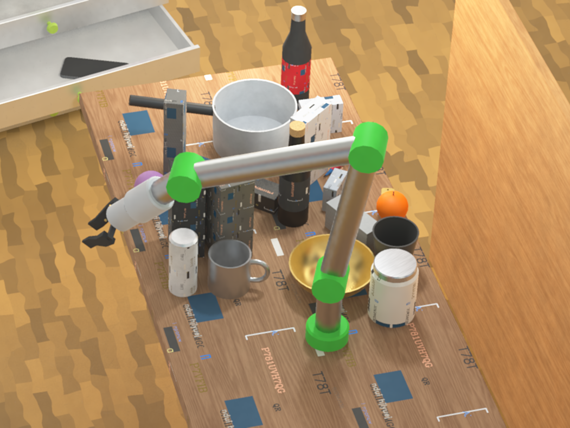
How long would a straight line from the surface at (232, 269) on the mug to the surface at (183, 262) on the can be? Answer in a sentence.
The 3D distance between the surface at (232, 269) on the mug and the surface at (183, 262) on the can comes to 0.1 m.
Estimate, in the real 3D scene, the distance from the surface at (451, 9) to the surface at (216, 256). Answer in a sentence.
Between the surface at (451, 9) and the surface at (216, 256), the distance is 2 m.
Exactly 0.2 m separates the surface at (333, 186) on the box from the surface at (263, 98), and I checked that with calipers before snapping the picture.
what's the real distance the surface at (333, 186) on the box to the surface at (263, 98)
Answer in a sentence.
The distance from the surface at (333, 186) on the box to the surface at (263, 98) is 0.2 m.
